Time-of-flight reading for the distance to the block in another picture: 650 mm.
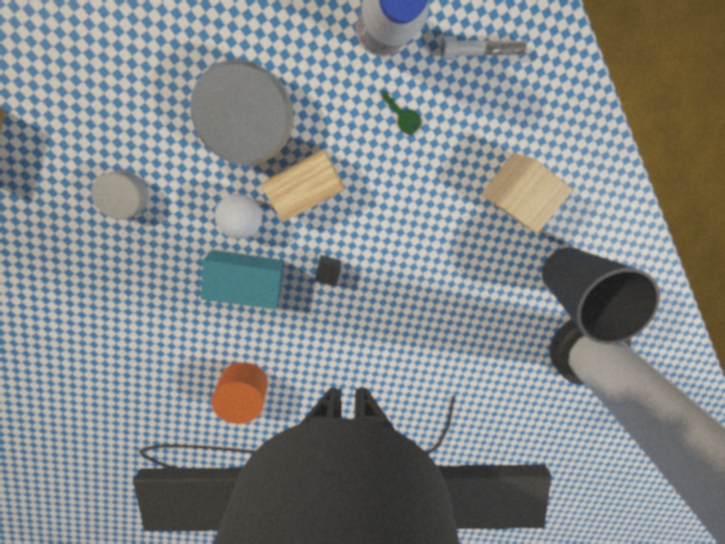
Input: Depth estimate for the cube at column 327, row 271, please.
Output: Approximately 430 mm.
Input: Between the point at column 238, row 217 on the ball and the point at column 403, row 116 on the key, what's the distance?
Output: Estimated: 180 mm.
